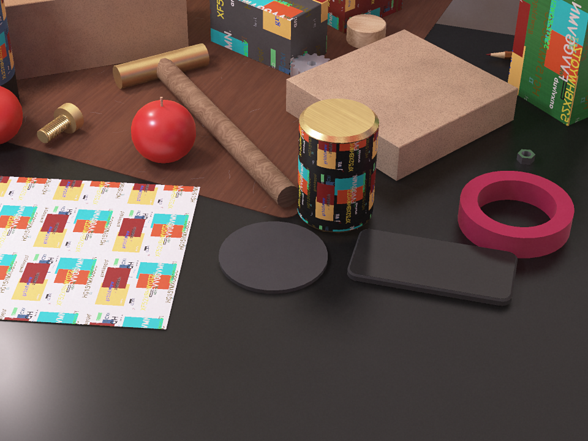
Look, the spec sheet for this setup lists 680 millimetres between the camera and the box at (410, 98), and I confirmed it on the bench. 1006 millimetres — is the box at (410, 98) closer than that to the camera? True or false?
true
